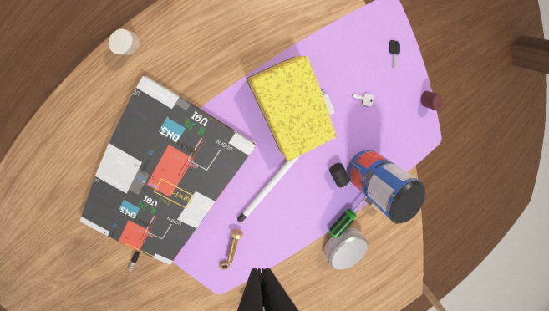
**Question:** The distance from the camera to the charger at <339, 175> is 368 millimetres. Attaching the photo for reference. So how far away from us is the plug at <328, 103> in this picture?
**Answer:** About 338 millimetres

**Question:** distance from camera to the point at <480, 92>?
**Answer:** About 1637 millimetres

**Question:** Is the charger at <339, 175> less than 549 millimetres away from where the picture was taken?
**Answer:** Yes

